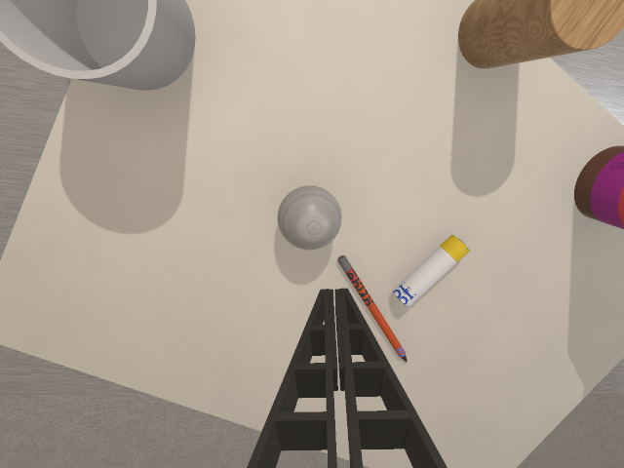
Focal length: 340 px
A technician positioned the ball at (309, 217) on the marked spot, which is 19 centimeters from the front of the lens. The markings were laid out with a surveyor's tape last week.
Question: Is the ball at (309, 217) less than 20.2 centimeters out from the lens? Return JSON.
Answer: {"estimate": true}

